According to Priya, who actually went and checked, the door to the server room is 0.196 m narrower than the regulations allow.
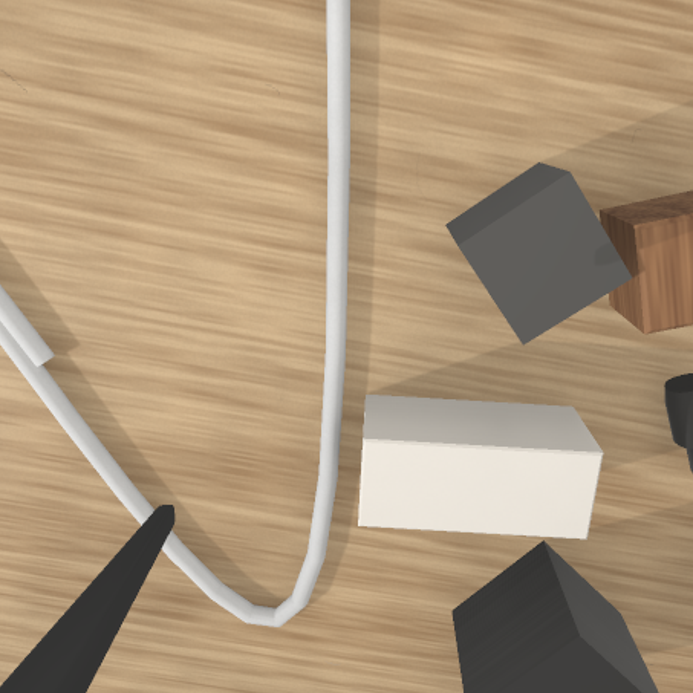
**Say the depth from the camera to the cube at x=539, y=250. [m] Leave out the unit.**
0.158

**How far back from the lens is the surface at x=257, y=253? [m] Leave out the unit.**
0.195

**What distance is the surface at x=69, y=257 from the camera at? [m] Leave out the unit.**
0.198

